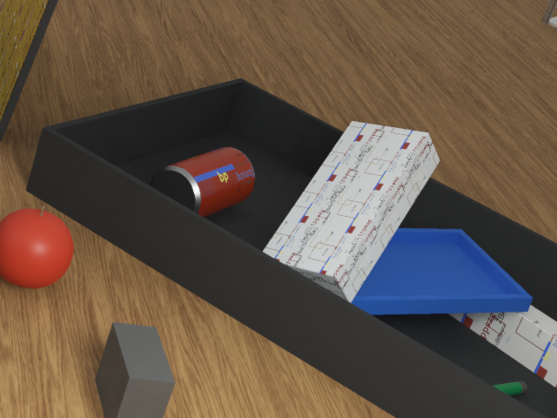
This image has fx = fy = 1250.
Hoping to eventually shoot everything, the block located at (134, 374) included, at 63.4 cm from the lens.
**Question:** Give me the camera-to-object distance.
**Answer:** I'd say 97.3 cm.

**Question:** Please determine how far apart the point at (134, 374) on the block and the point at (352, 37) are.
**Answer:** About 137.1 cm.

